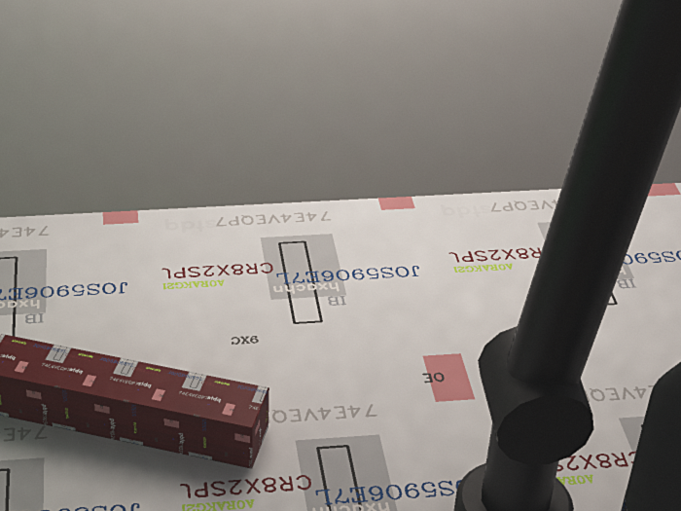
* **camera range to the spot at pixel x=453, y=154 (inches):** 65.5
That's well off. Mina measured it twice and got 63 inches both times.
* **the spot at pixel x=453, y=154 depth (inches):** 63
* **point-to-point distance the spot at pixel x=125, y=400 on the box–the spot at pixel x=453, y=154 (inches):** 26.7
